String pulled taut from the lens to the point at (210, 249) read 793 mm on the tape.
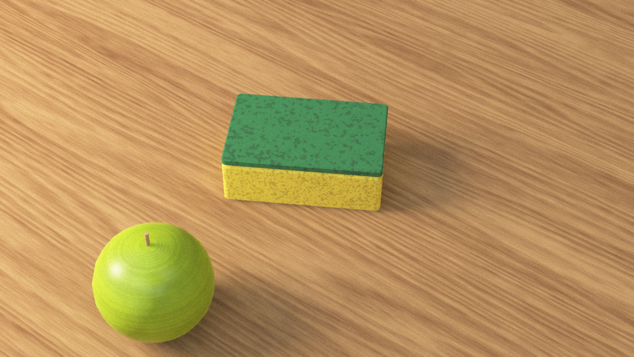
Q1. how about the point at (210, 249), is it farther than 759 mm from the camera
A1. yep

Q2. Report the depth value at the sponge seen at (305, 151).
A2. ~806 mm

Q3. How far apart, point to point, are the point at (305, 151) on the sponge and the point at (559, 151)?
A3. ~232 mm

